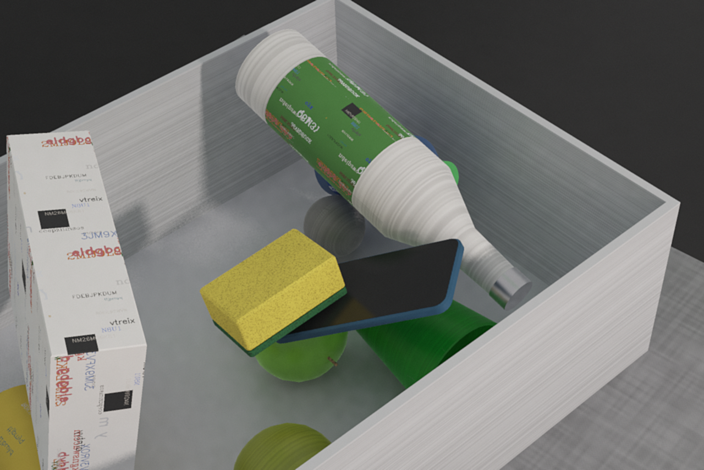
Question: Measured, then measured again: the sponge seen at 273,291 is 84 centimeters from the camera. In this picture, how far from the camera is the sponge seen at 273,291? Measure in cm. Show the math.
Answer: Distance = 84.0 cm (as stated)
No estimate is needed, so the answer is 84.0 cm.
